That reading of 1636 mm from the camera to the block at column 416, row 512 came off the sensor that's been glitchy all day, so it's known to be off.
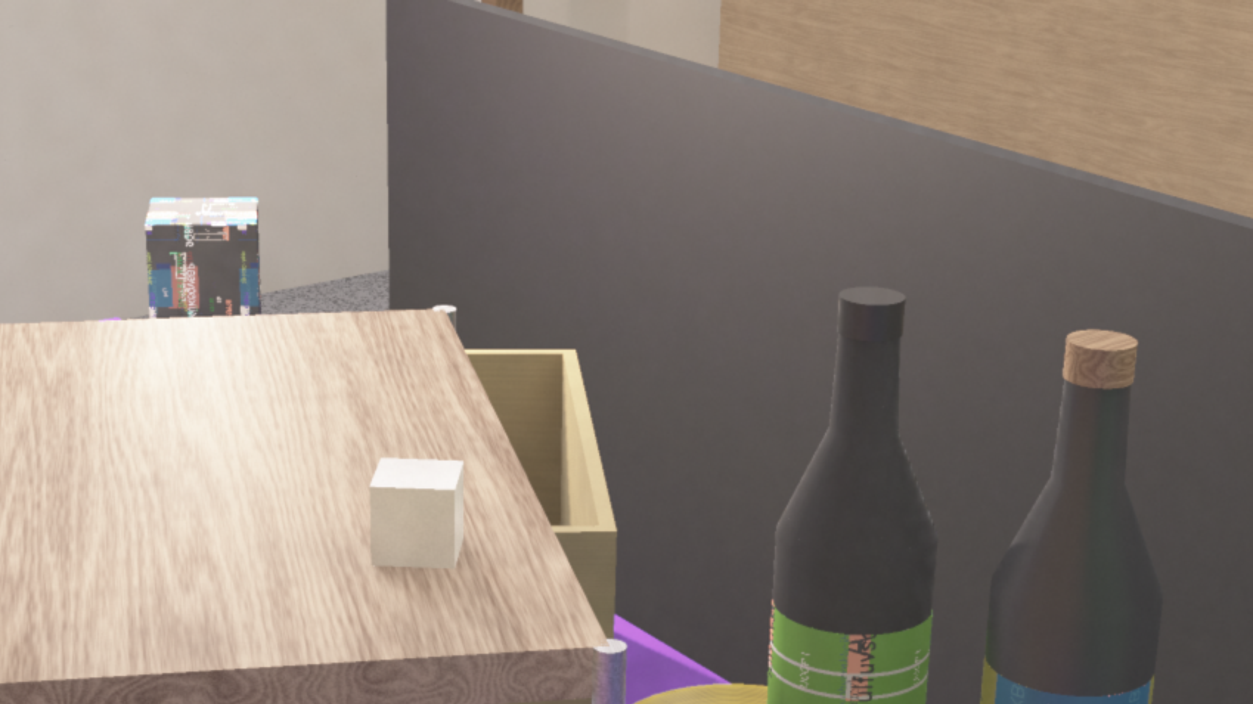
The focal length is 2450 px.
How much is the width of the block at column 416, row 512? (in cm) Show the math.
Distance ~ 81.0 cm
Endpoints: (371, 512), (462, 512)
Apparent span = 462 - 371 = 91 px
Physical span = distance * apparent span / focal length = 81.0 * 91 / 2450 = 3.0 cm
